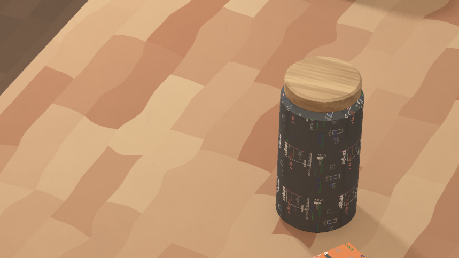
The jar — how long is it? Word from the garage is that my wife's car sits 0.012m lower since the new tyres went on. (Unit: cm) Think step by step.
Depth ~ 215.2 cm
Edge pixels: (312, 232), (325, 56)
Apparent span = sqrt((325 - 312)**2 + (232 - 56)**2) = 176 px
Focal length ~ 2390 px
Actual span = depth * apparent span / focal length = 215.2 * 176 / 2390 = 15.8 cm
